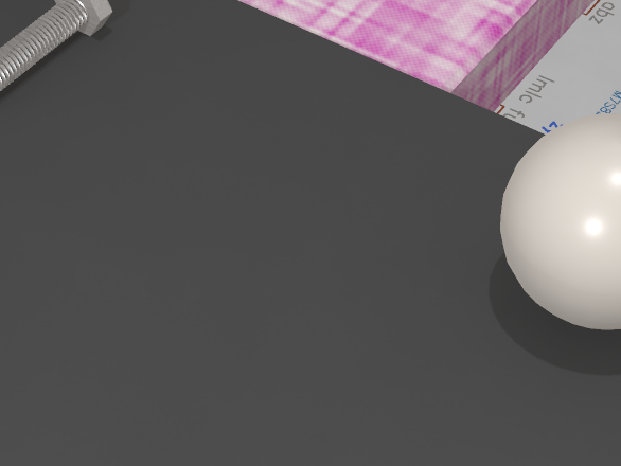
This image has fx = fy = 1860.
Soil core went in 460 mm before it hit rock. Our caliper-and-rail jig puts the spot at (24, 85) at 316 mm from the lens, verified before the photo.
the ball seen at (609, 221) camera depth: 257 mm.
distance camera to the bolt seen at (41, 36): 315 mm.
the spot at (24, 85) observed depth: 316 mm.
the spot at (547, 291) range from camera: 265 mm.
